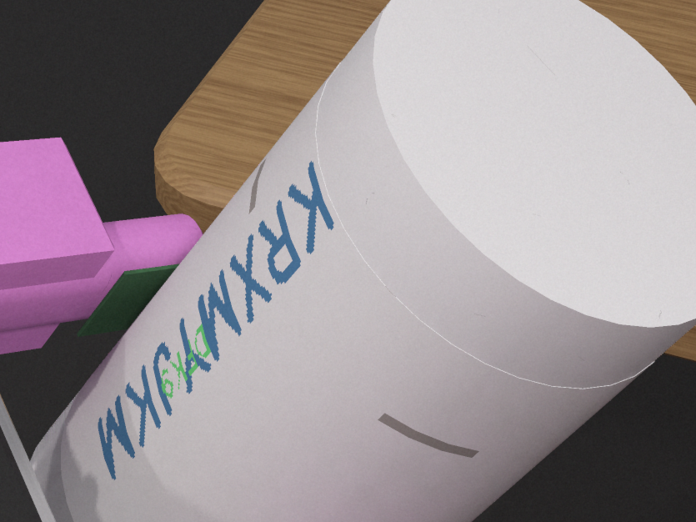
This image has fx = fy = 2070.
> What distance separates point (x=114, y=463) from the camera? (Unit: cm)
~31.4 centimetres
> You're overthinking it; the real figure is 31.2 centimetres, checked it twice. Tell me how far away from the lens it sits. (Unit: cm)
31.2 centimetres
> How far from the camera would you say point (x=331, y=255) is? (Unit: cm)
~26.9 centimetres
